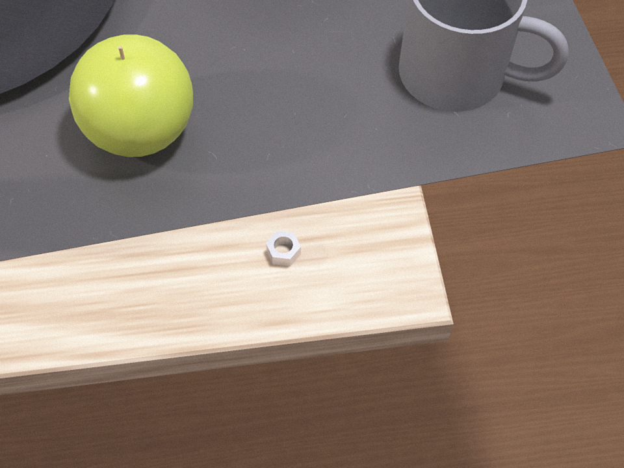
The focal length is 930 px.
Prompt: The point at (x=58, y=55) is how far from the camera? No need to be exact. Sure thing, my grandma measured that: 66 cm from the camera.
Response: 66 cm.

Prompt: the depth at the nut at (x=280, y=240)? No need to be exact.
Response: Approx. 60 cm.

